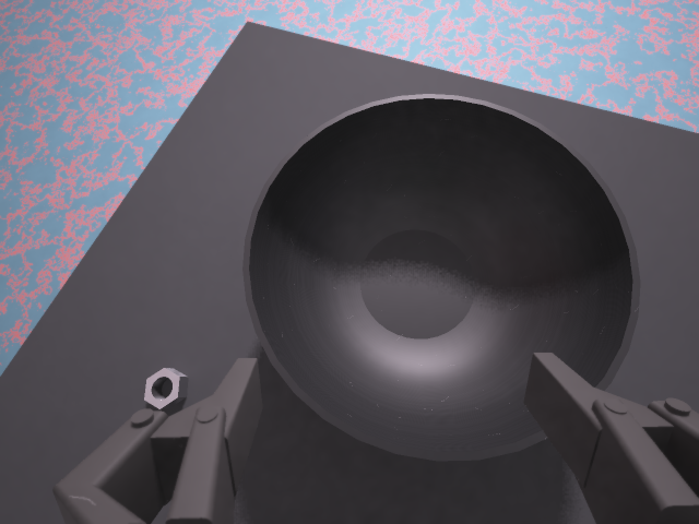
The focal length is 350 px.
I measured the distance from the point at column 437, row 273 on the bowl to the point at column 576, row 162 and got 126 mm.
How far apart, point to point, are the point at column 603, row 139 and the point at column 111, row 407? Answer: 501 mm
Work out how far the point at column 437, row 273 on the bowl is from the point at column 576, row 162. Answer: 126 mm
